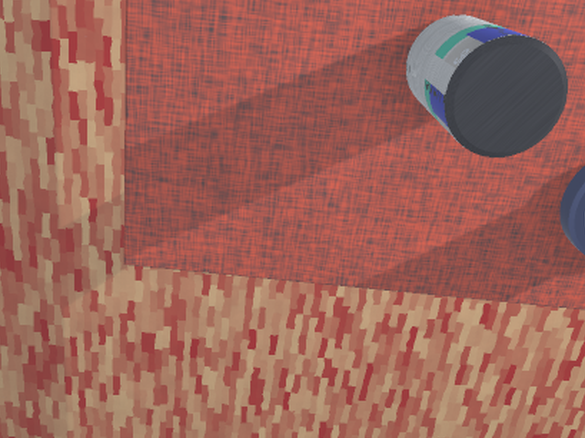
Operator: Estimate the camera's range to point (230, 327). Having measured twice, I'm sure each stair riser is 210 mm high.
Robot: approx. 1461 mm
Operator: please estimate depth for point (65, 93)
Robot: approx. 1249 mm
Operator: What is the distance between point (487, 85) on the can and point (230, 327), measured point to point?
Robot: approx. 1179 mm
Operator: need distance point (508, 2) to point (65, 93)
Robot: approx. 995 mm
